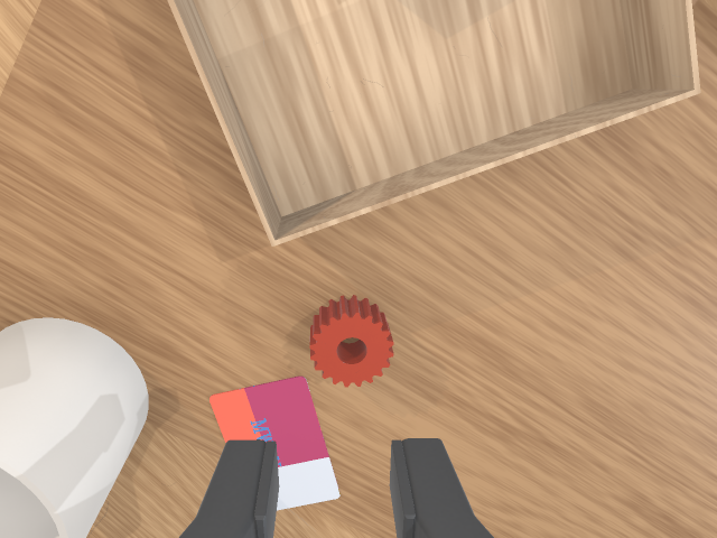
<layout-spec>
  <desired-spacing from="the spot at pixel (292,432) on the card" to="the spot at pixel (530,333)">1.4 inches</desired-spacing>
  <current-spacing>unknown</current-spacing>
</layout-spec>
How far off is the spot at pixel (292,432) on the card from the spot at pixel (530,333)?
about 5.4 inches

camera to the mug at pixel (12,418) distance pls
about 6.9 inches

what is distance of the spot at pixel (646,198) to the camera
about 9.5 inches

